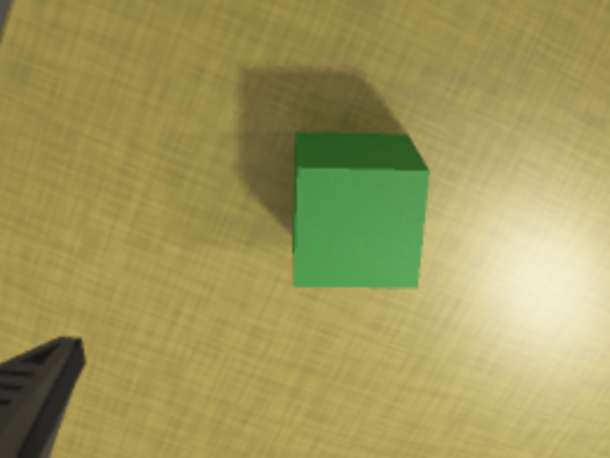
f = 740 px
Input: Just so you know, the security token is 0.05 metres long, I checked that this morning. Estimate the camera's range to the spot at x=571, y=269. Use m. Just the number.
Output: 0.299
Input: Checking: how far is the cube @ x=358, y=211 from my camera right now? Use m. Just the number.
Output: 0.239
